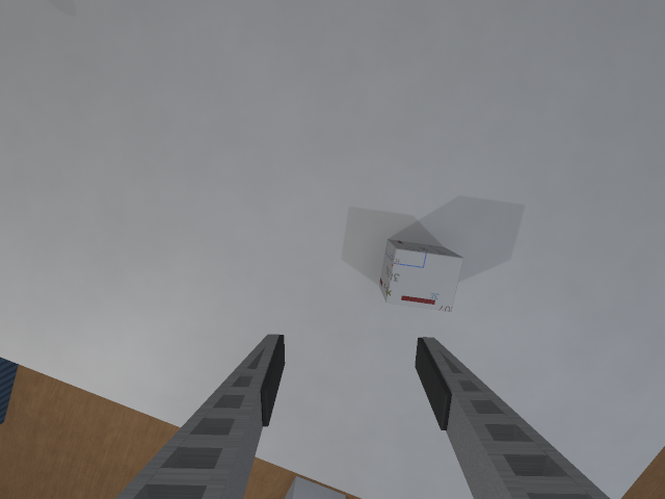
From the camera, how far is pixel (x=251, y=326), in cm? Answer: approx. 41.8 cm
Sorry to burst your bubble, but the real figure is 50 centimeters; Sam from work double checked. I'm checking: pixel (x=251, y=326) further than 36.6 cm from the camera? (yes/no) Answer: yes
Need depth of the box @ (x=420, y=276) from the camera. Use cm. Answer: approx. 39.6 cm
